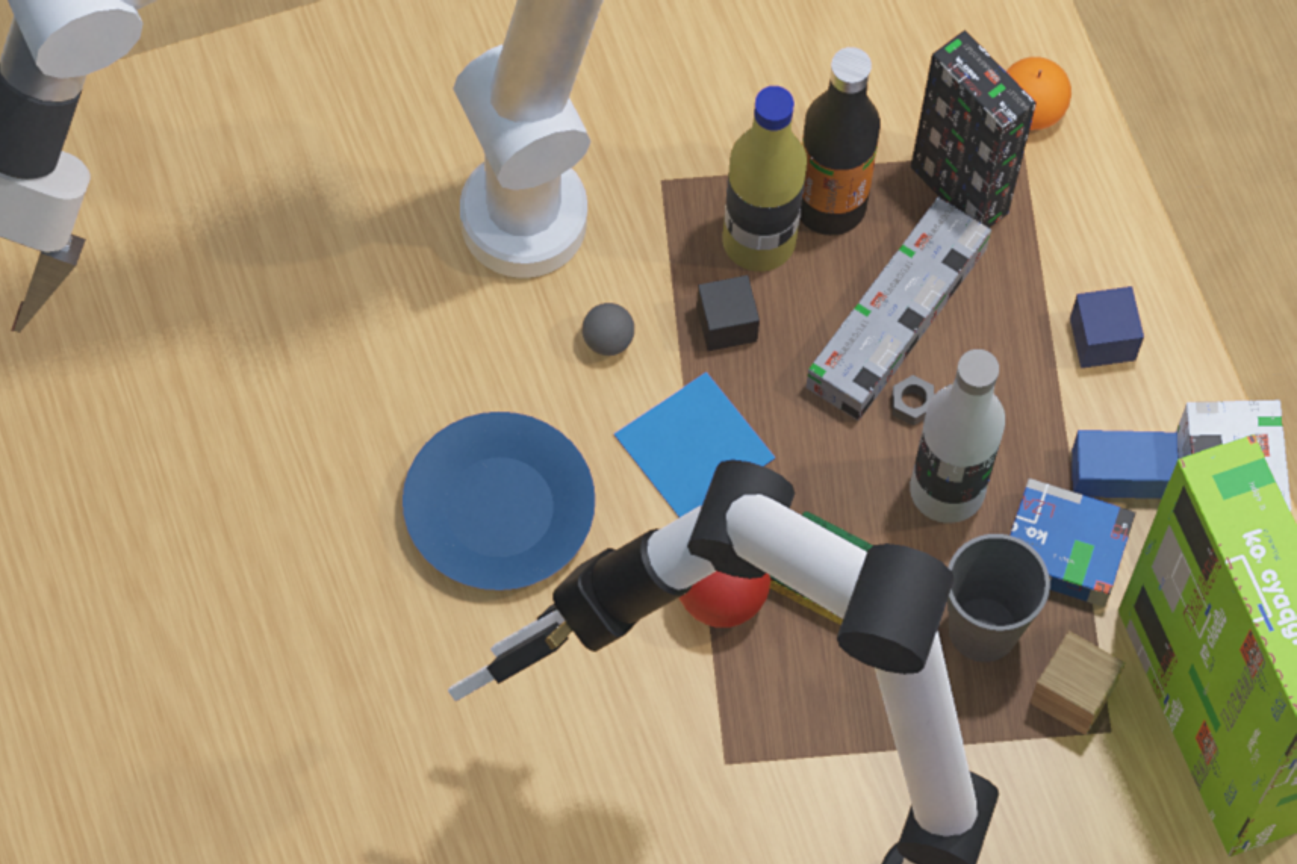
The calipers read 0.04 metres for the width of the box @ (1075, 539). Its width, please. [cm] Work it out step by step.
Actual size = 4.0 cm (given)
No estimate is needed, so the answer is 4.0 cm.
